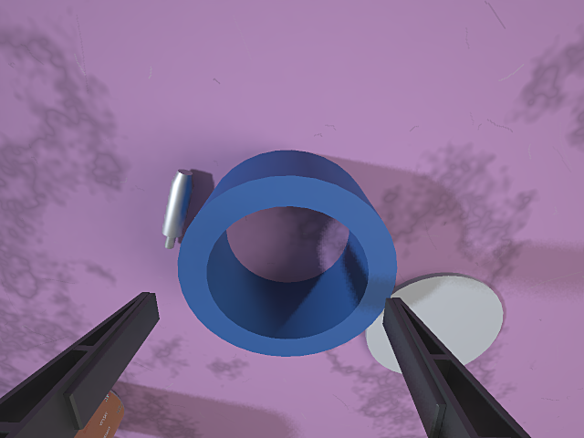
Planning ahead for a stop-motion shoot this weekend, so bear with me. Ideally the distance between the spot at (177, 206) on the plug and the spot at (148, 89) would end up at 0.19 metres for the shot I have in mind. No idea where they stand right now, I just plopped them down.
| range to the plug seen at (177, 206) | 0.16 metres. |
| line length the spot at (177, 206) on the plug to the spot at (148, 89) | 0.06 metres. |
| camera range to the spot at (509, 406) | 0.257 metres. |
